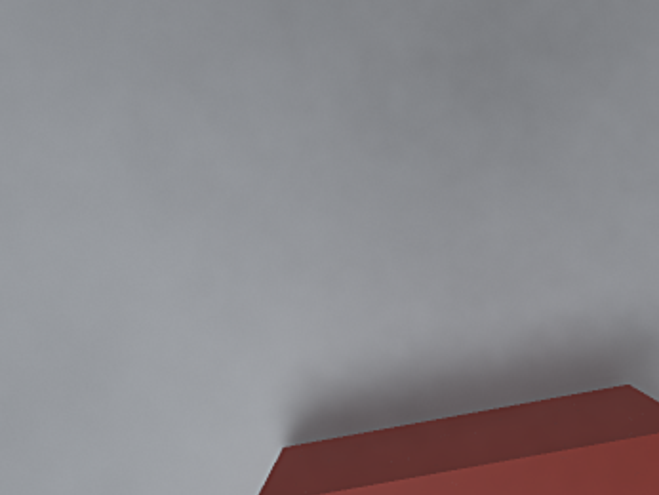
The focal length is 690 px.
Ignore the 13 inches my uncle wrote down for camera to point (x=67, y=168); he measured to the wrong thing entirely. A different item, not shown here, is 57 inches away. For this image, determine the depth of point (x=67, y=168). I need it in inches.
10 inches
